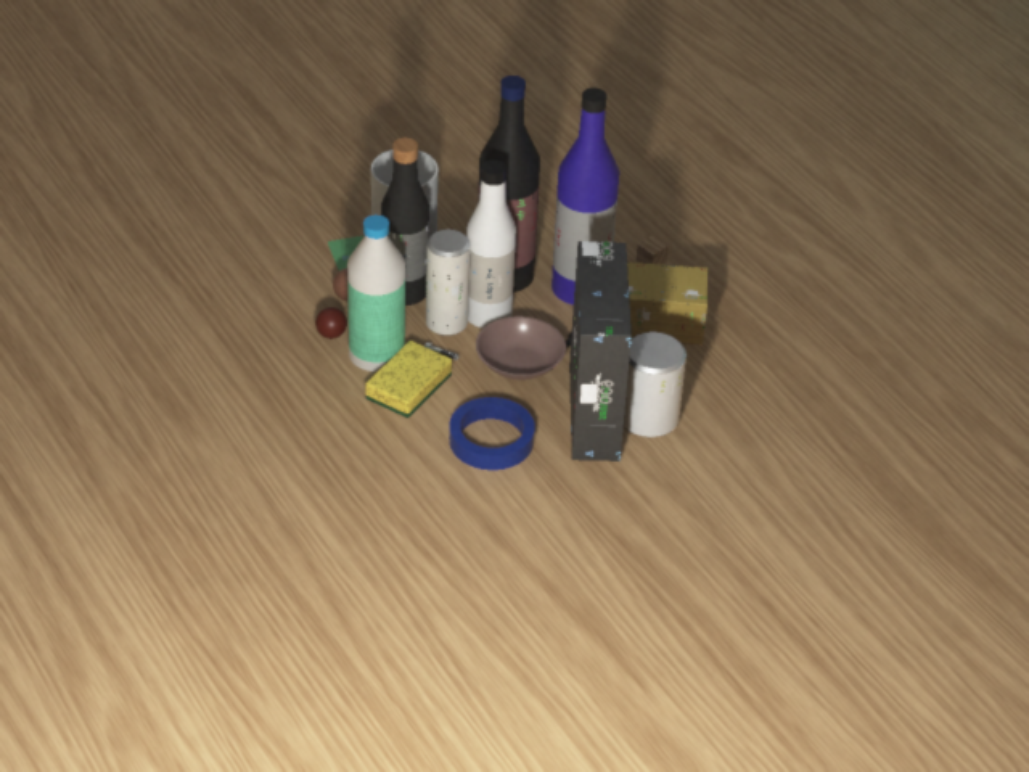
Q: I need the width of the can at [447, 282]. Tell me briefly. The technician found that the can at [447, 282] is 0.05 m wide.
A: 0.05 m
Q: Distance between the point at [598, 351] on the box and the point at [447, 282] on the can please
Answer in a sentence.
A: It comes to 0.28 m.
